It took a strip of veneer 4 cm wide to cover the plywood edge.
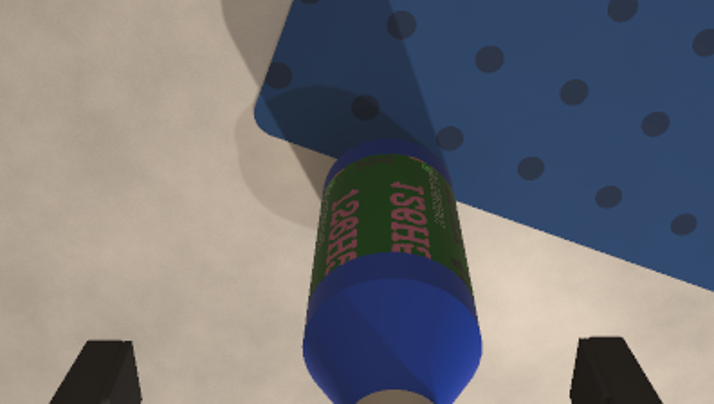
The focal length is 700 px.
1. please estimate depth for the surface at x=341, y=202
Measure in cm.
28.8 cm
